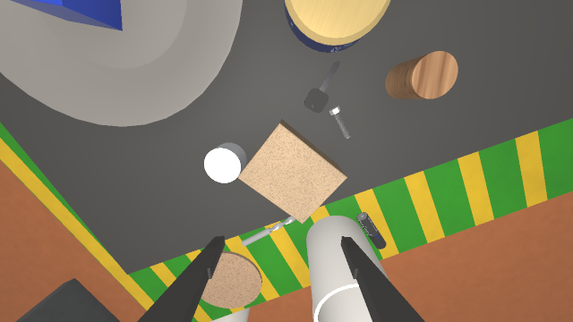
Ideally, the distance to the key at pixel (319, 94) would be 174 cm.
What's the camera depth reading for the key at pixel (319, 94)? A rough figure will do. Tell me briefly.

It's 20 cm away.

